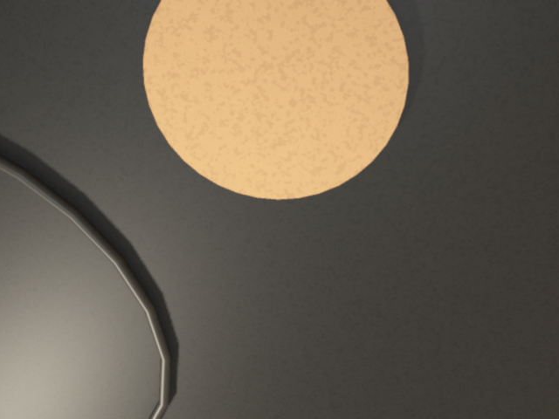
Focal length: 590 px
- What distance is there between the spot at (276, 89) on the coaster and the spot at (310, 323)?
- 10.6 cm
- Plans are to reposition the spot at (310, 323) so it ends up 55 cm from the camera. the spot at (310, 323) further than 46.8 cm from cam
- No
